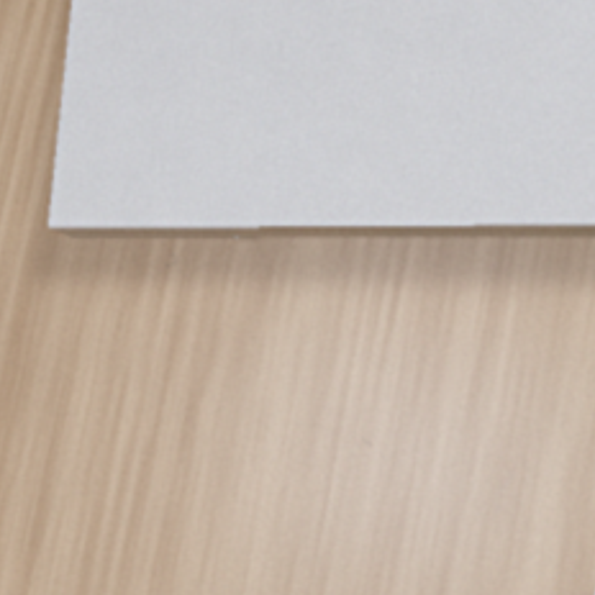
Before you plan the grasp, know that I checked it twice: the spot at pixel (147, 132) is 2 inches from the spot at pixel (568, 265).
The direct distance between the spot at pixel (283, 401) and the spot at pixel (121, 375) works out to 0.8 inches.
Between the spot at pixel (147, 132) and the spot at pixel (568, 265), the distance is 2 inches.
